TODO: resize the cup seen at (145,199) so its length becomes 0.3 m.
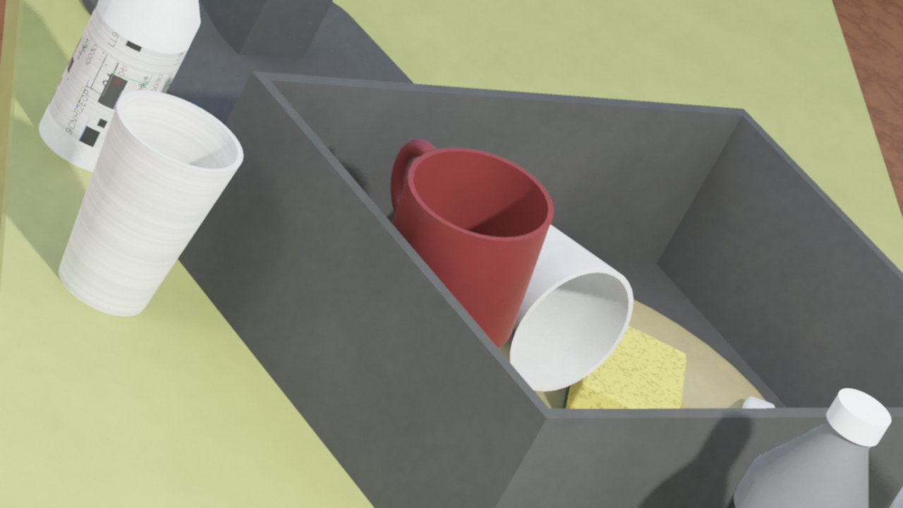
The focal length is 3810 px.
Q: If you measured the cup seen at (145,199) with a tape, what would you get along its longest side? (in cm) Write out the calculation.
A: Distance from the camera ≈ 206.5 cm
Endpoints: (72, 293), (196, 106)
Apparent size = √((196 − 72)² + (293 − 106)²) = 224 px
True size = distance from the camera × apparent size ÷ focal length = 206.5 × 224 ÷ 3810 = 12.1 cm
